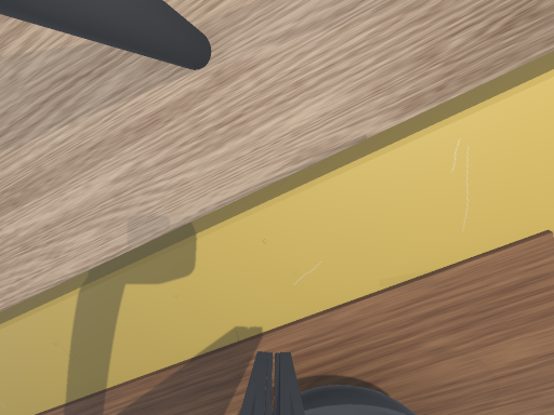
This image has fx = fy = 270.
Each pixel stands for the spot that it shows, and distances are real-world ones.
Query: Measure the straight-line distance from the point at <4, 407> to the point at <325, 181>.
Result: about 0.248 meters
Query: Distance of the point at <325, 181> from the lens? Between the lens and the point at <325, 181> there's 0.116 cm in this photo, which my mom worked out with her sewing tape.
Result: I think there's been a mix-up: it looks like 0.116 meters, not 0.116 cm.
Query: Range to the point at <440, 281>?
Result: about 0.133 meters
